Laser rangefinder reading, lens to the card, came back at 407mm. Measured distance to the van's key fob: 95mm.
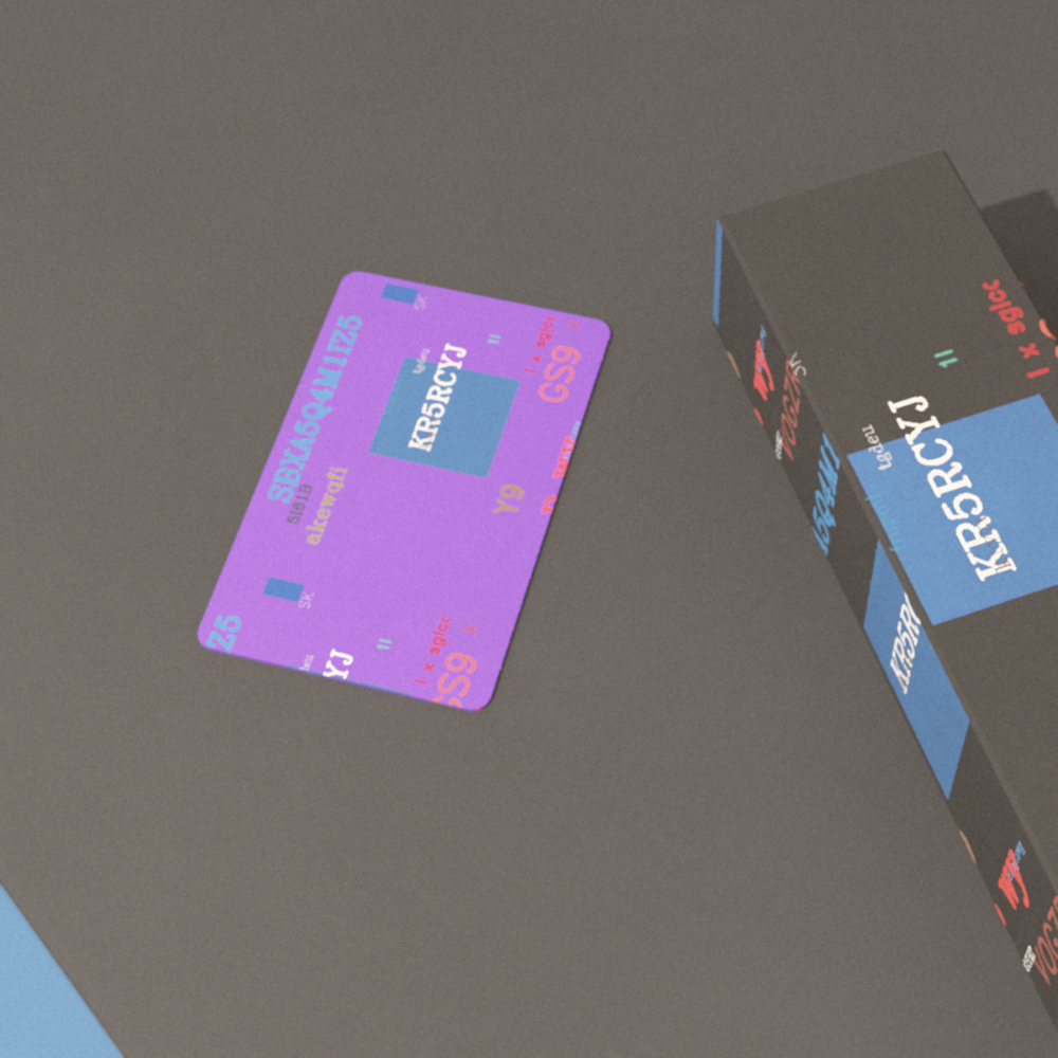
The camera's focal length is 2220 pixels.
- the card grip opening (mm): 54
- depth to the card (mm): 407
